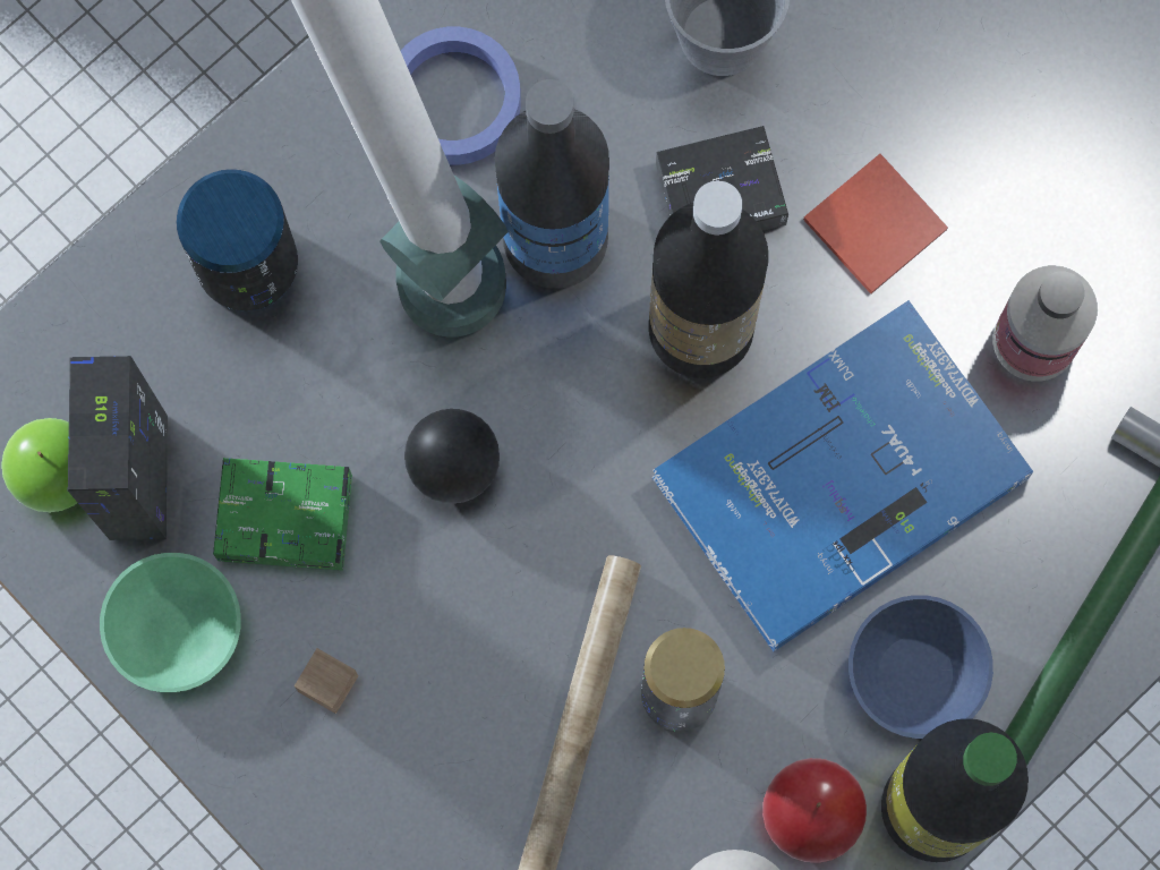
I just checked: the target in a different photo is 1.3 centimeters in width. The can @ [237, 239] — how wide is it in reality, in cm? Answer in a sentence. The width of the can @ [237, 239] is 7 centimeters.
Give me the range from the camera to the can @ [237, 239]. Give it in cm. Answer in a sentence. Relative to the camera, the can @ [237, 239] sits at a depth of 207 centimeters.
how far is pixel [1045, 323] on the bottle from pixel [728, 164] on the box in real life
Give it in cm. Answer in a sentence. The segment joining pixel [728, 164] on the box and pixel [1045, 323] on the bottle has a length of 26 centimeters.
